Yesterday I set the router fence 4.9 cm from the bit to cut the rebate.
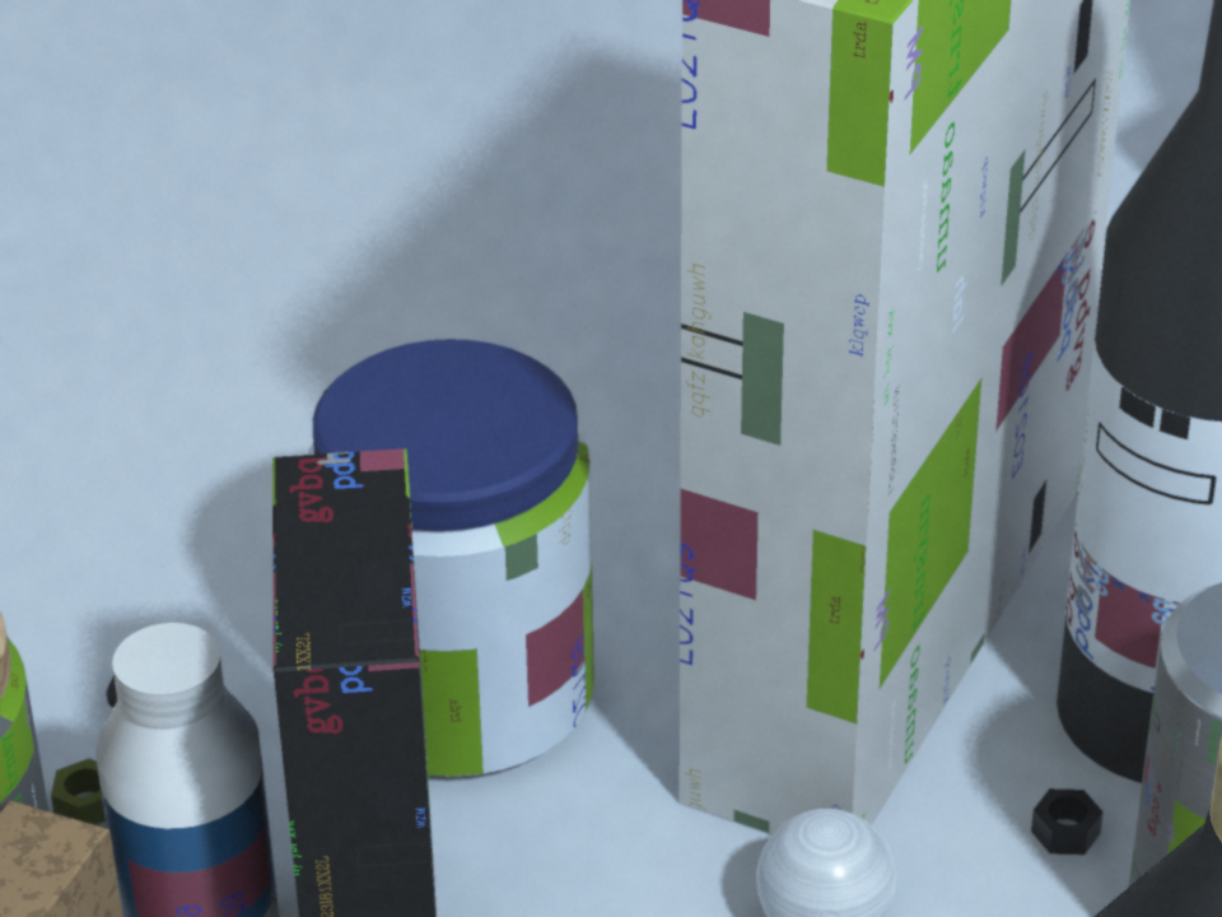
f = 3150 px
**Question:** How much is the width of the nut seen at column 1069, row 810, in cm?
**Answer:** About 2.2 cm.

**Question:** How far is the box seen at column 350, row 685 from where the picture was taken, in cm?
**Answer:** Estimated at 82.1 cm.

